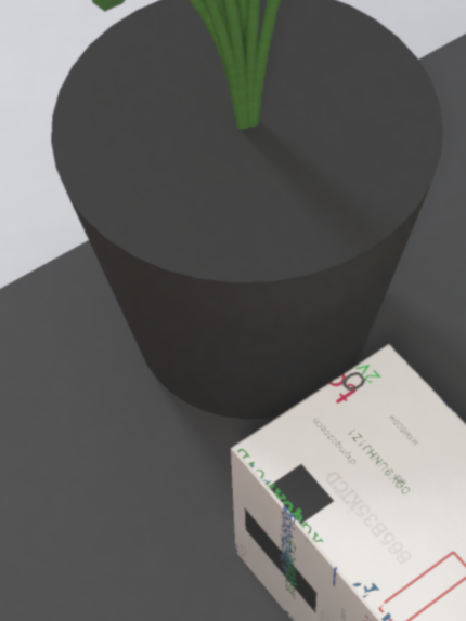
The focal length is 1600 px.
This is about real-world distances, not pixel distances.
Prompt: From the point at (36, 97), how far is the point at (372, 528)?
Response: 121.5 cm or so.

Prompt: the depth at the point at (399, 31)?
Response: The depth is 170.3 cm.

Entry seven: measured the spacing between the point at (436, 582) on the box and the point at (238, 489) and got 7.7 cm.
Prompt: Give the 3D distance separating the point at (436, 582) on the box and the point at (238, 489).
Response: It comes to 7.7 cm.

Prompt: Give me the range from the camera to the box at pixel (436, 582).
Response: The camera is 47.1 cm from the box at pixel (436, 582).

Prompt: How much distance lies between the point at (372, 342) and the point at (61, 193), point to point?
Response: It comes to 93.5 cm.

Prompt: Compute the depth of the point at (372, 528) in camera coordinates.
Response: It's 48.1 cm away.

